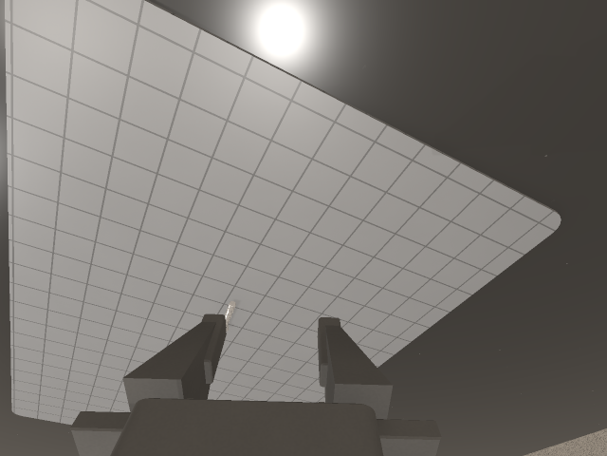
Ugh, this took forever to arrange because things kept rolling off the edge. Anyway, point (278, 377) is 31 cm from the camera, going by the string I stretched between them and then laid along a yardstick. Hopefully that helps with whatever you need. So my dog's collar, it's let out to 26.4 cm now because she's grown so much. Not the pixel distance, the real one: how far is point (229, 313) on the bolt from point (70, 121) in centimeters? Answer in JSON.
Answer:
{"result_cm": 13.9}
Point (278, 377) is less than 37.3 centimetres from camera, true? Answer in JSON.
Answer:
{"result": true}
